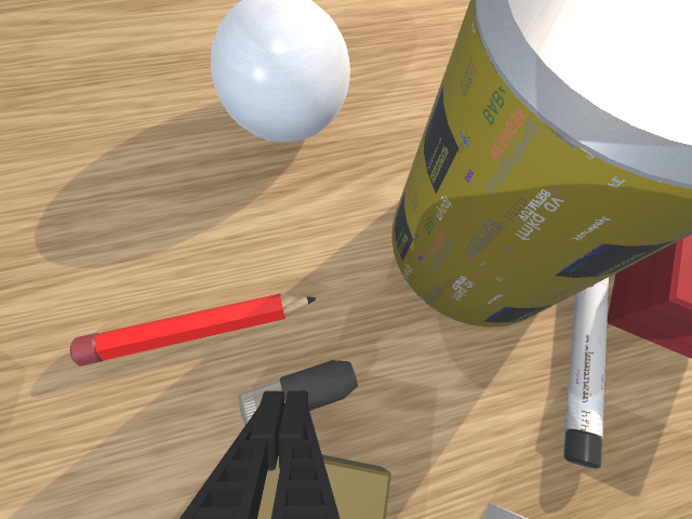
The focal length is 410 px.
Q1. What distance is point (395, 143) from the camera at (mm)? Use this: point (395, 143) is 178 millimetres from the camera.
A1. 178 millimetres.

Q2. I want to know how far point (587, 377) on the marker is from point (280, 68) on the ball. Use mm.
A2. Approx. 142 millimetres.

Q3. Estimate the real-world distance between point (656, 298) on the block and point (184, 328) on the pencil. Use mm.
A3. Approx. 151 millimetres.

